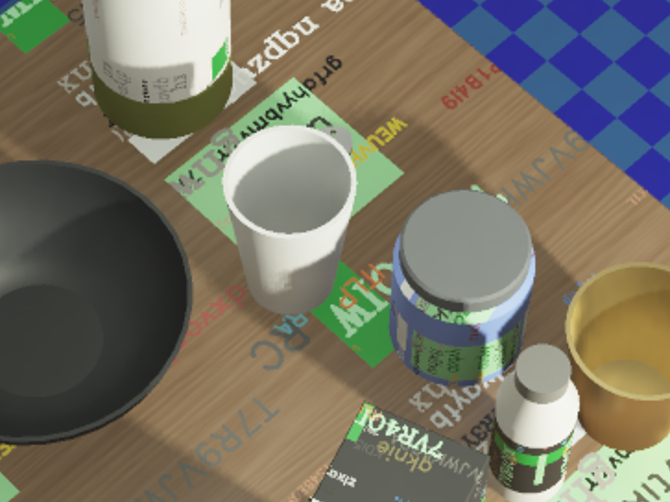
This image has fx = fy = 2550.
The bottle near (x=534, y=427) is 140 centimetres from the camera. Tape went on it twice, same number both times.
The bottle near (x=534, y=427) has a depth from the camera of 140 centimetres.
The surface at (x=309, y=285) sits 151 centimetres from the camera.
